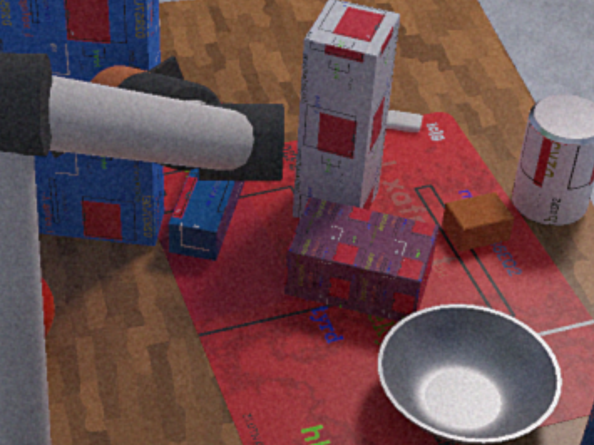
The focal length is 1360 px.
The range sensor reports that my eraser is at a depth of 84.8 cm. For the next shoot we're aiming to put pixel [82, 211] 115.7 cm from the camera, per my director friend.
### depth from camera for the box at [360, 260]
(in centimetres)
~122.6 cm

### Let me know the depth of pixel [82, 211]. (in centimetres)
~128.6 cm

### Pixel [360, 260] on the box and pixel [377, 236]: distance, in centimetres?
~3.5 cm

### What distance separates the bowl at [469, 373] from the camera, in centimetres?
~120.5 cm

